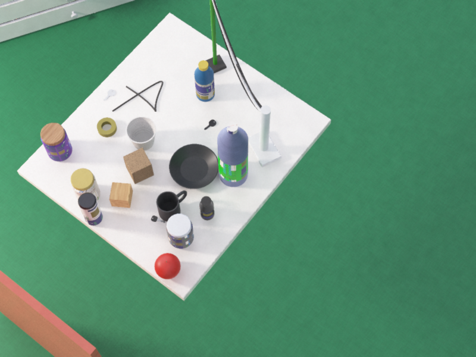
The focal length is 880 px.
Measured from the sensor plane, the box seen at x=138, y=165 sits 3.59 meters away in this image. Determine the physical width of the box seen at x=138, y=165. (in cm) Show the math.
Distance from the camera ≈ 359.0 cm (given)
Edge pixels: (127, 171), (149, 160)
Span in the image = √((149 - 127)² + (171 - 160)²) = 25 px
Physical span = distance from the camera · span in the image / focal length = 359.0 · 25 / 880 = 10.2 cm
